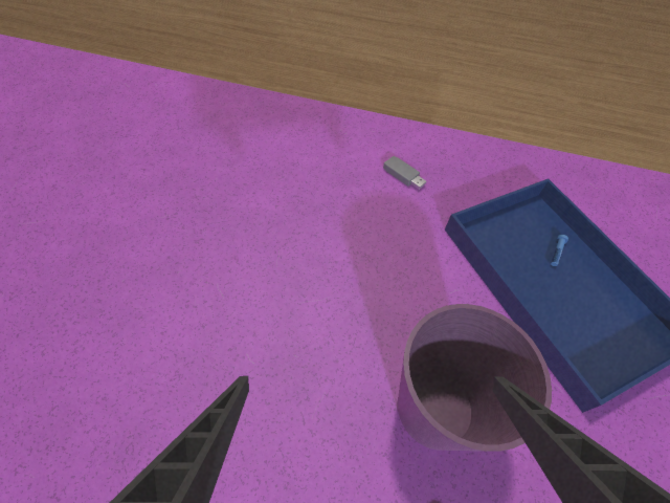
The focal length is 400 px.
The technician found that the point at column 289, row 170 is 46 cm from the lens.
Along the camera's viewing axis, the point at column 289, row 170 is 46 cm out.
